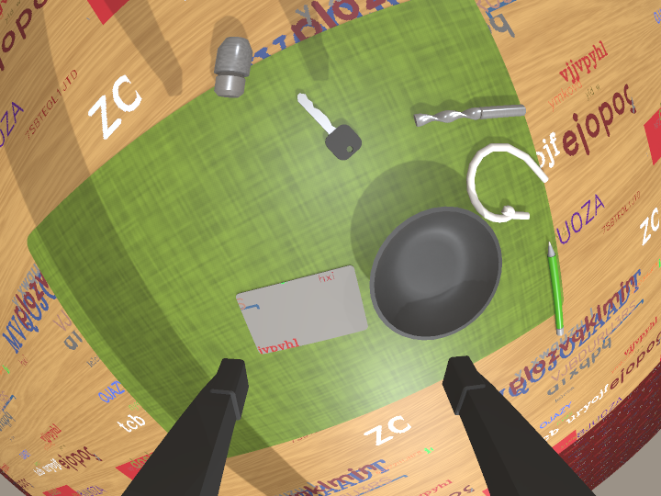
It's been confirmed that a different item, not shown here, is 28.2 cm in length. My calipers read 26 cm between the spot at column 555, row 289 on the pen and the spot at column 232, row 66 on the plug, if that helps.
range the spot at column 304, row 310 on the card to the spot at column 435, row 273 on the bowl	8.5 cm
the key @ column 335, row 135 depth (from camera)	17 cm
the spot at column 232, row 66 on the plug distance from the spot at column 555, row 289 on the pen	26 cm
